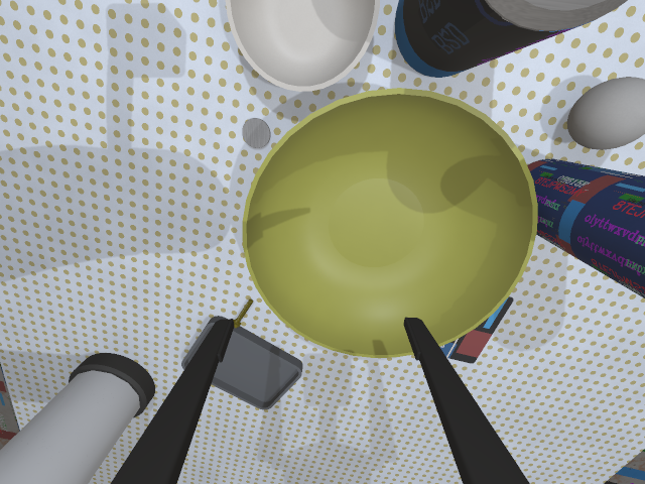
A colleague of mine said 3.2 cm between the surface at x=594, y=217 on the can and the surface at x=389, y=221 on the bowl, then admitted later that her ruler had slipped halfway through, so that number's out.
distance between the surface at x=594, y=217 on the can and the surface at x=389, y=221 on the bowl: 12.5 cm
